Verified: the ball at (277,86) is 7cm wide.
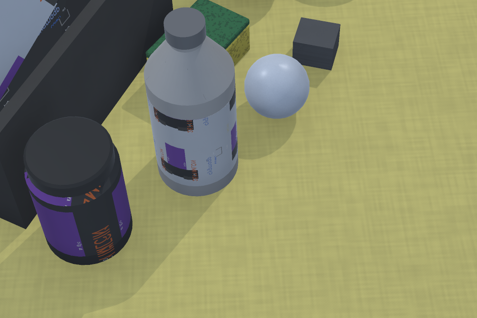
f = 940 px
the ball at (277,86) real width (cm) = 7
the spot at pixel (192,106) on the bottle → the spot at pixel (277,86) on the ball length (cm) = 15
